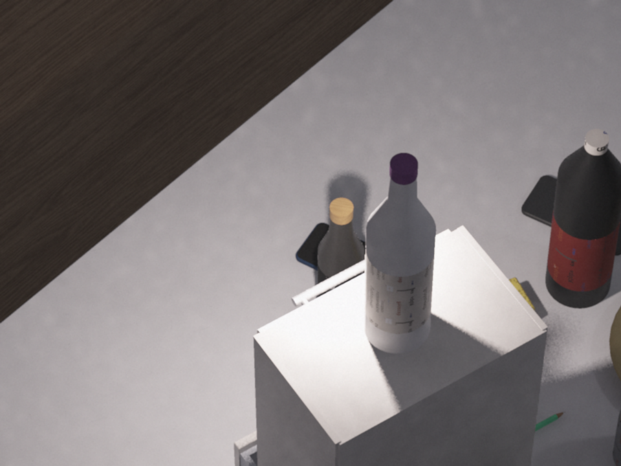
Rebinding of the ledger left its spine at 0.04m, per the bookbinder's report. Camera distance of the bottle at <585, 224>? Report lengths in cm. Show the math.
Physical size ≈ 8.7 cm
Edge pixels: (552, 214), (619, 222)
Size in pixels = √((619 - 552)² + (222 - 214)²) = 67 px
Focal length ≈ 2710 px
Depth = focal length · physical size / size in pixels = 2710 · 8.7 / 67 = 351.9 cm
